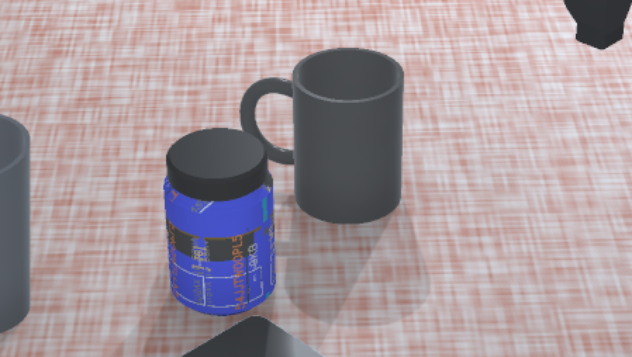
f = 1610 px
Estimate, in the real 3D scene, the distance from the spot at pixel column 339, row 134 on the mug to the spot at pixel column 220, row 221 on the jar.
Roughly 11.7 centimetres.
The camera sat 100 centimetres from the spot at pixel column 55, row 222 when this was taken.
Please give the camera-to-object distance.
100 centimetres.
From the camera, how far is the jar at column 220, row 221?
Roughly 87.7 centimetres.
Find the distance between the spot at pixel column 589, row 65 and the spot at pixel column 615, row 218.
Roughly 19.2 centimetres.
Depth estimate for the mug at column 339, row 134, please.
Roughly 96 centimetres.
